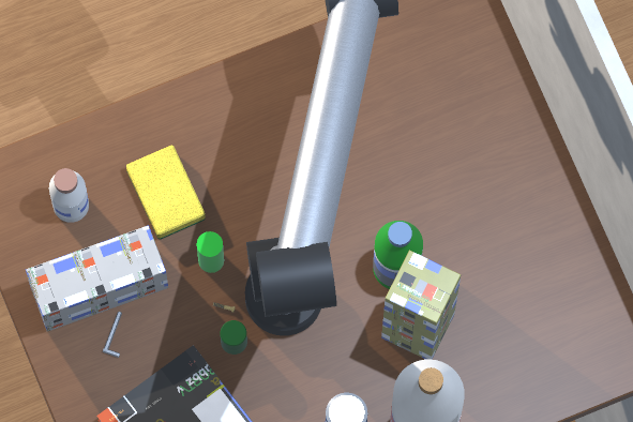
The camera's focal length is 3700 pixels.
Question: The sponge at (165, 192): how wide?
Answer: 0.07 meters.

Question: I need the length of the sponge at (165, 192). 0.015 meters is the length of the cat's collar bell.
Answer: 0.11 meters.

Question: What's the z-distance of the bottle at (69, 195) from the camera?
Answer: 4.76 meters.

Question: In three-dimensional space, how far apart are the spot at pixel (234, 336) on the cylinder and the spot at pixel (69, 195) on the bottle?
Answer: 0.28 meters.

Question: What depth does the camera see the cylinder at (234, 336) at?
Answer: 4.77 meters.

